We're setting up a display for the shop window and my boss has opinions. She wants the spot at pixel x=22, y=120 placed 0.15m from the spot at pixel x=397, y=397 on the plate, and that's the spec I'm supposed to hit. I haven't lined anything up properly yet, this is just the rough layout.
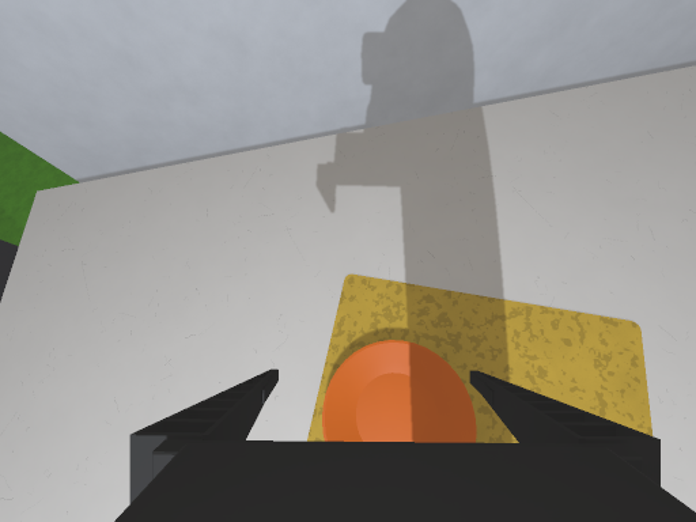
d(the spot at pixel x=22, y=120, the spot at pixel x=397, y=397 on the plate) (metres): 0.74
